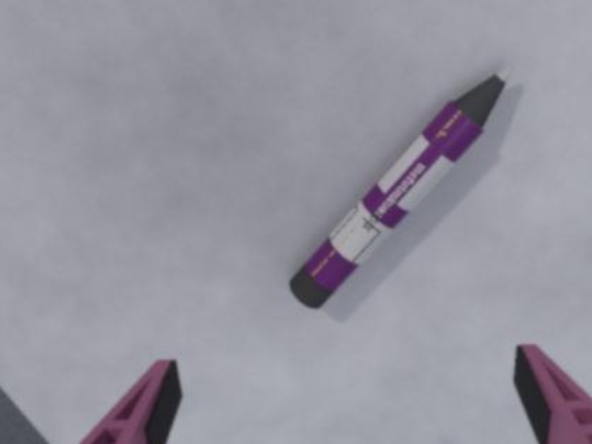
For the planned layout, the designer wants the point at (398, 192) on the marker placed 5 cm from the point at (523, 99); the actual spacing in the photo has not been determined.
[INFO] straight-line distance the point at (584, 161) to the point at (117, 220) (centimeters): 19
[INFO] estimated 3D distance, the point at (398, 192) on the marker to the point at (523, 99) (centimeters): 6
